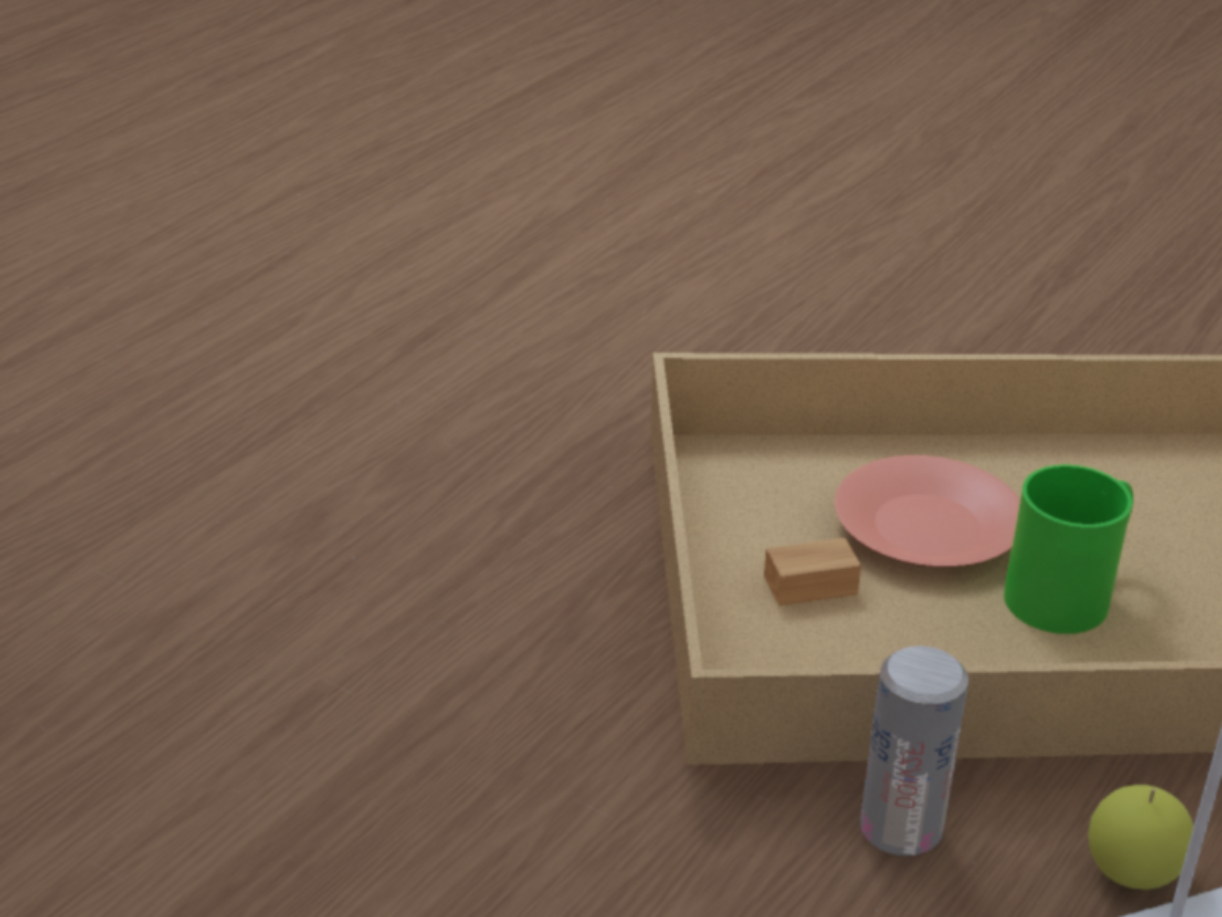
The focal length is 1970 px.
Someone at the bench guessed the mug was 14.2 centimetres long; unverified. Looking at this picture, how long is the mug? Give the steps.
Distance from the camera ~ 142.8 cm
Opposite edges: (1046, 631), (1084, 467)
Apparent size = sqrt((1084 - 1046)**2 + (631 - 467)**2) = 168 px
True size = distance from the camera * apparent size / focal length = 142.8 * 168 / 1970 = 12.2 cm
